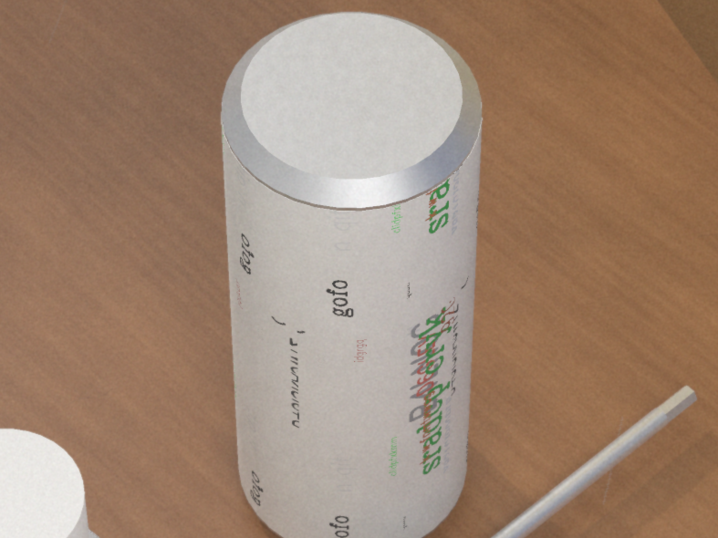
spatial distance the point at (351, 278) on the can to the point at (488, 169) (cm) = 16.4
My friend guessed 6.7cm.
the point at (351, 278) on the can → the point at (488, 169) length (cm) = 16.4
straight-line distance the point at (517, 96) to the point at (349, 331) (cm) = 17.5
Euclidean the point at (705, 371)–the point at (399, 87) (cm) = 15.6
